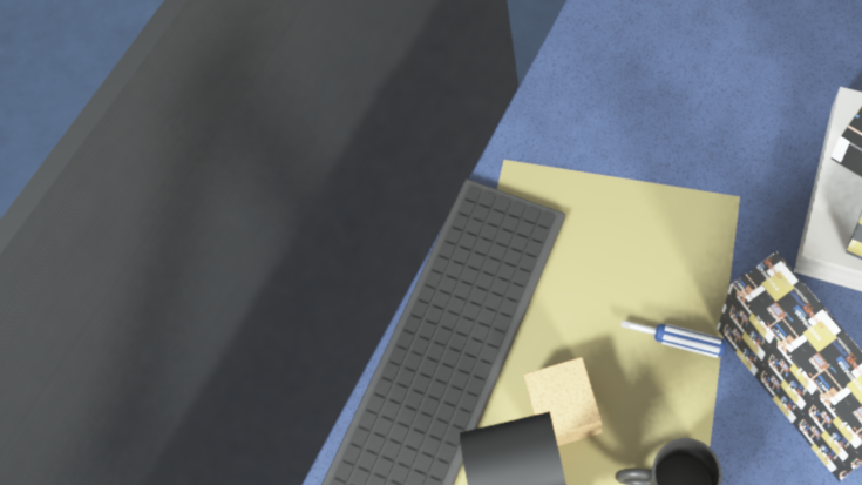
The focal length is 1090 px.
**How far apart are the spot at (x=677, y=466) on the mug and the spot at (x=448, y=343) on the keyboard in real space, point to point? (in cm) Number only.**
28.3

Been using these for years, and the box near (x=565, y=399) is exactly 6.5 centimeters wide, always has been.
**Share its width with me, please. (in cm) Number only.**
6.5

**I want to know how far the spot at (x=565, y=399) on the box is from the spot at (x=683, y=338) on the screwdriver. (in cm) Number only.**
15.5

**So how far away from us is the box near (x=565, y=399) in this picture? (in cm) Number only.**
116.5

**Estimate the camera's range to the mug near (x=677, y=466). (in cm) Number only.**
117.7

